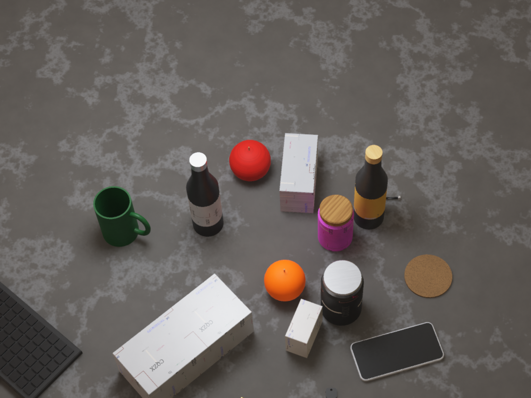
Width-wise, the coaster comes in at 9 cm.
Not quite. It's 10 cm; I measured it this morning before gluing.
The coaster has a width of 10 cm.
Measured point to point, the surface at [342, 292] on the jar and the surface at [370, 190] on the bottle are 23 cm apart.
